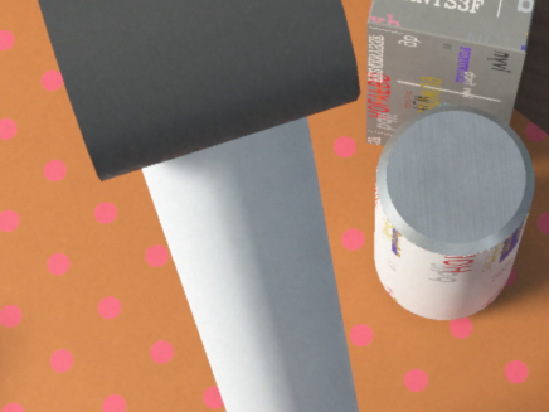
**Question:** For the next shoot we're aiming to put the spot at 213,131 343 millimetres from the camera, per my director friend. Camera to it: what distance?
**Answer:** About 408 millimetres from the camera.

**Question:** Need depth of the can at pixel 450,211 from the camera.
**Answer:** 736 millimetres.

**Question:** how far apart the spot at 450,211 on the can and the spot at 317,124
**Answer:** 158 millimetres or so.

